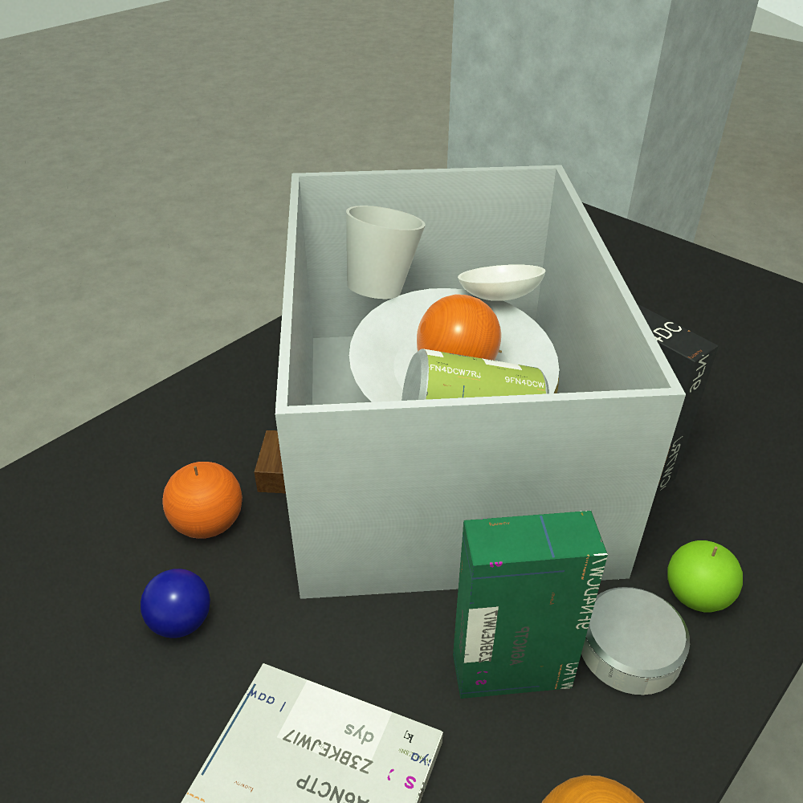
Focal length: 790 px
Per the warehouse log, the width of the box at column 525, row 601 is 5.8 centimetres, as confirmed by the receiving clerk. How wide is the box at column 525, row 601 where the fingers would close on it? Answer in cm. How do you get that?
True size = 5.8 cm (your figure)
There's nothing to calculate: the width is 5.8 cm.
